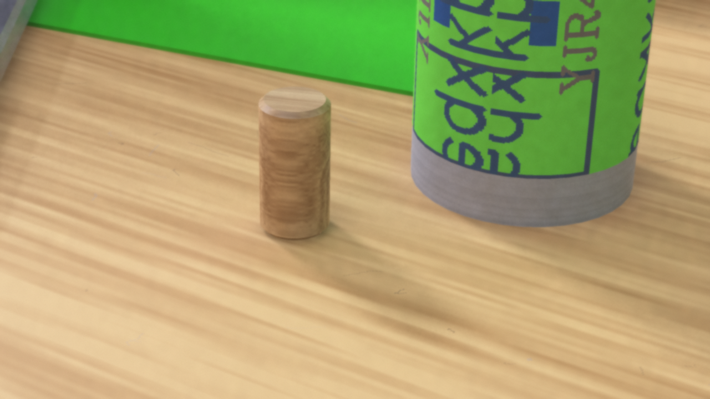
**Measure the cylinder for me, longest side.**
4.1 centimetres

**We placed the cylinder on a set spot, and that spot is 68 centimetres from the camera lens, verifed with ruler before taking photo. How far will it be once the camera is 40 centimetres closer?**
28 centimetres

